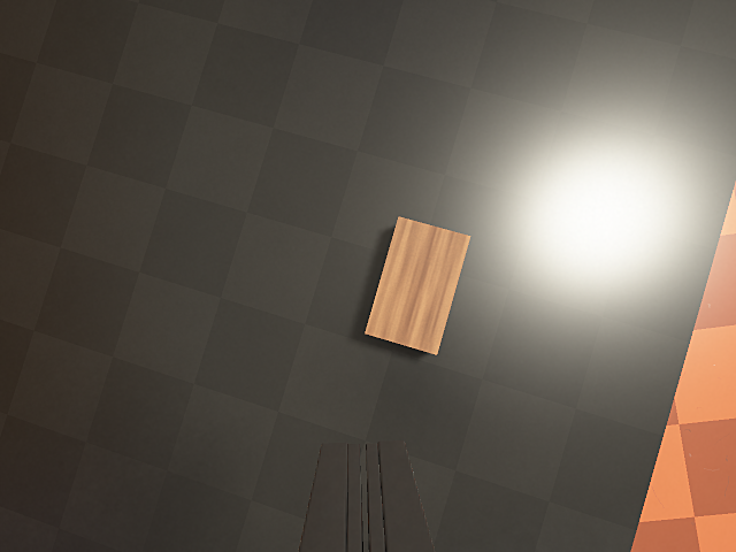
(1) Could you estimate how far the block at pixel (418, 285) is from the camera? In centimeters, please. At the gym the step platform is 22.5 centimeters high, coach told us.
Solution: 24.1 centimeters
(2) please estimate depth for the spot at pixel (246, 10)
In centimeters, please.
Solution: 27.9 centimeters
